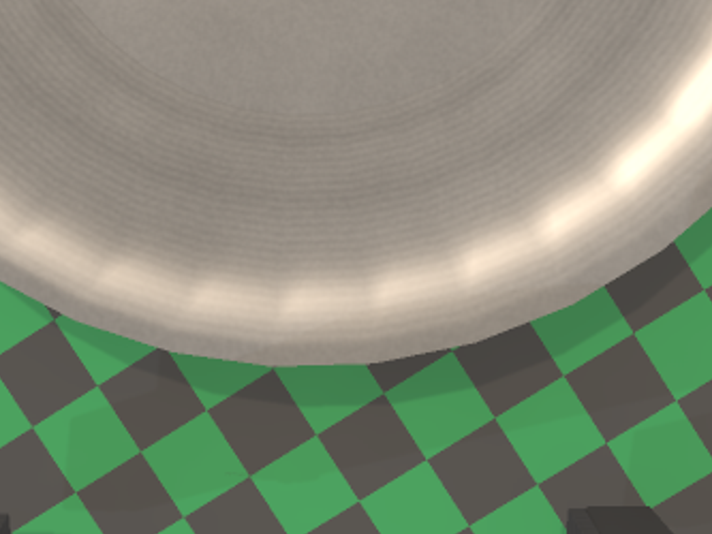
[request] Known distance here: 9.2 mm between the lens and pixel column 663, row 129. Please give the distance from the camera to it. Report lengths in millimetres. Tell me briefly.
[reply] 9.2 mm can't be right. It looks like about 122 mm.
